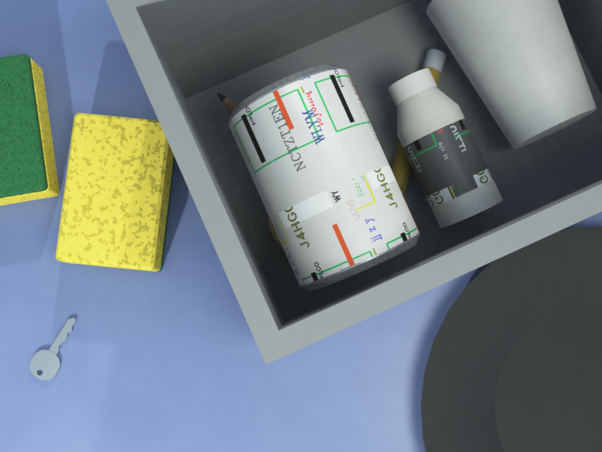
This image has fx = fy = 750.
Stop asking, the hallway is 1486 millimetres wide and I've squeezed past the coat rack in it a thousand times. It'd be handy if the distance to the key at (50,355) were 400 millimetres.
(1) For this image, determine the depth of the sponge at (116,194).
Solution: ~501 millimetres.
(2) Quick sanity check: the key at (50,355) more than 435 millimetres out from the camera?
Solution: Yes.
